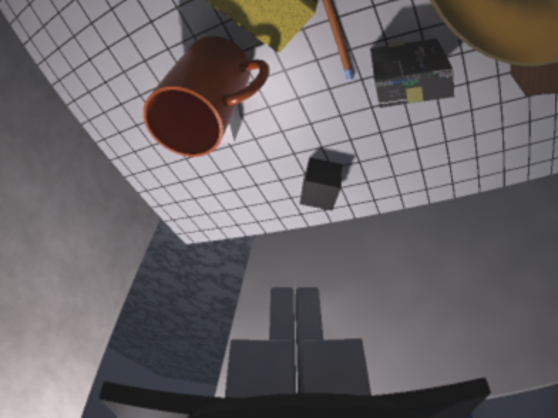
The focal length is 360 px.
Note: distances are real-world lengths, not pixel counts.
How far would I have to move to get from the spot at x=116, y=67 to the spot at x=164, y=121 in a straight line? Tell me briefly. The distance is about 13.4 cm.
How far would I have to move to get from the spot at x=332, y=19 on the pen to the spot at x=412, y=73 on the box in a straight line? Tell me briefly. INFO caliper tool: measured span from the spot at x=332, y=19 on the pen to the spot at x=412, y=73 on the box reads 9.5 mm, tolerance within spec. 9.5 mm can't be right. It looks like about 9.5 cm.
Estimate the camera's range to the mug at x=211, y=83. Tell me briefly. Roughly 29.5 cm from the viewpoint.
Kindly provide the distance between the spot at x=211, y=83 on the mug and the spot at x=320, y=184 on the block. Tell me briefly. Approximately 18.7 cm.
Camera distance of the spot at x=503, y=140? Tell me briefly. Around 38.1 cm.
